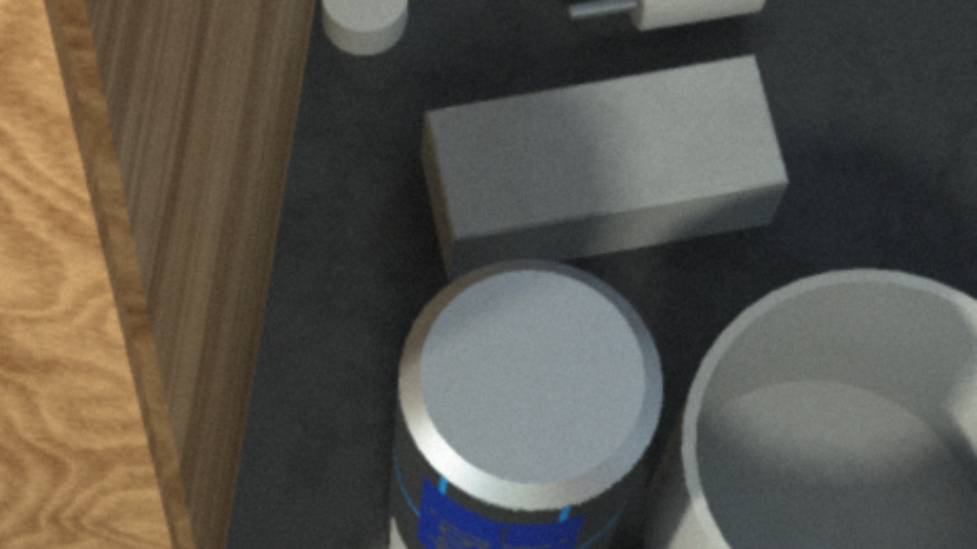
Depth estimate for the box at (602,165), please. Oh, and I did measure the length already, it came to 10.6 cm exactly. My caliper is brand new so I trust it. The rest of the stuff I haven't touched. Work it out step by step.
Real size = 10.6 cm (given)
Edge pixels: (431, 197), (776, 136)
Apparent size = √((776 - 431)² + (197 - 136)²) = 350 px
Focal length ≈ 2530 px
Depth = focal length · real size / apparent size = 2530 · 10.6 / 350 = 76.6 cm
